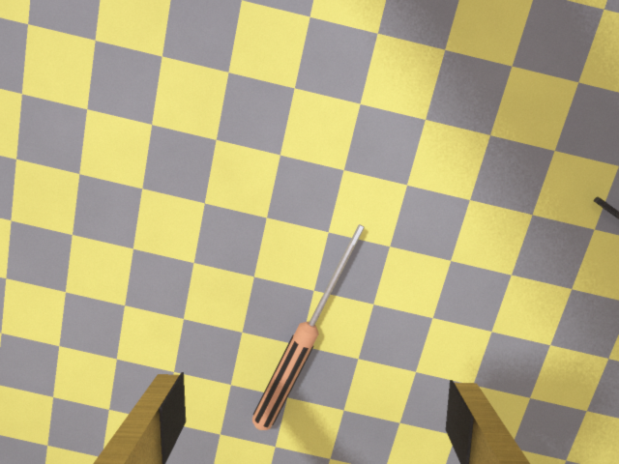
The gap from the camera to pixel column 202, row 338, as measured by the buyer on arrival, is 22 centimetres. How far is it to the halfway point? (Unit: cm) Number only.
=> 11
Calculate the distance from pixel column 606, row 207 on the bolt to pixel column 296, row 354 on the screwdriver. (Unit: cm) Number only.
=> 16.1
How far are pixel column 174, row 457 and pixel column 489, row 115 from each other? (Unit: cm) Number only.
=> 24.1
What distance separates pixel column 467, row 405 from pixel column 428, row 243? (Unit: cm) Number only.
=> 9.3
